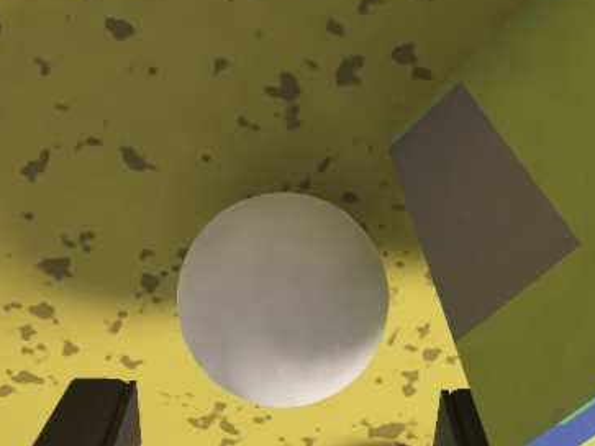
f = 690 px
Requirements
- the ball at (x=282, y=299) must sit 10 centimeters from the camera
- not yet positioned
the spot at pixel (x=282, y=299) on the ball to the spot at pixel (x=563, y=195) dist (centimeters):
5
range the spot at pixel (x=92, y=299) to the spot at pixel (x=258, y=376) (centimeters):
6
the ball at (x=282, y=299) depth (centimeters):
11
